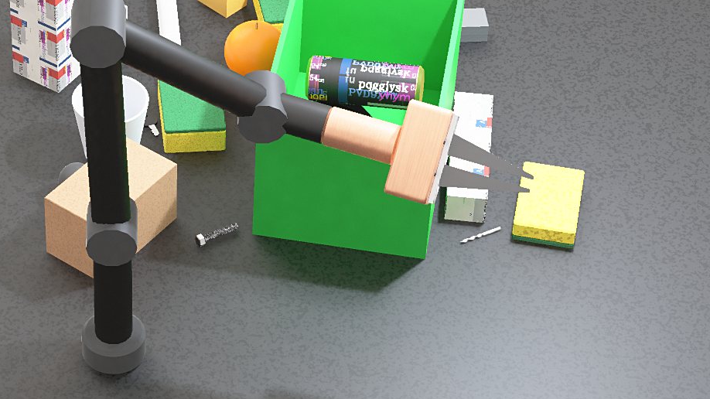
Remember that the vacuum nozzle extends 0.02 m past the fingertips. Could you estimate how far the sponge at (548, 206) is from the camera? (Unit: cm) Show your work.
Actual size ≈ 7.1 cm
Edges: (518, 200), (579, 209)
Size in pixels = √((579 − 518)² + (209 − 200)²) = 62 px
Focal length ≈ 2320 px
Depth = focal length × actual size ÷ size in pixels = 2320 × 7.1 ÷ 62 = 265.7 cm
